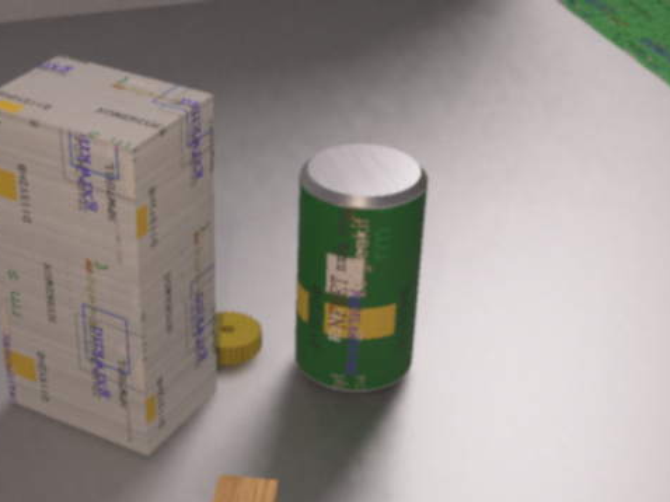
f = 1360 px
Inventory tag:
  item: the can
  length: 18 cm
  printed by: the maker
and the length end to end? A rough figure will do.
18 cm.
